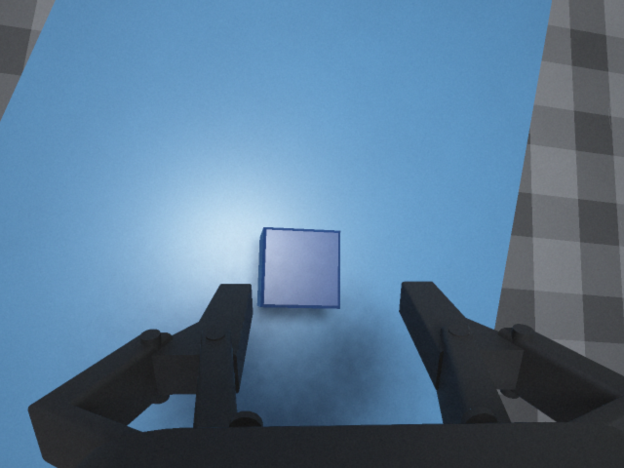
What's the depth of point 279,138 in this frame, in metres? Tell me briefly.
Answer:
I'd say 0.207 m.
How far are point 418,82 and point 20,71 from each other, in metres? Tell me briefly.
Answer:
0.204 m
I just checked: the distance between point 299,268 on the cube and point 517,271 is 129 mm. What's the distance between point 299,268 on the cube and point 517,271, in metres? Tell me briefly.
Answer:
From what you told me, 0.129 m.
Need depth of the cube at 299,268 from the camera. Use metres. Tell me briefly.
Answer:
It's 0.165 m away.
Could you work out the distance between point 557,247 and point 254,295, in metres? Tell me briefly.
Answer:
Straight line: 0.169 m.
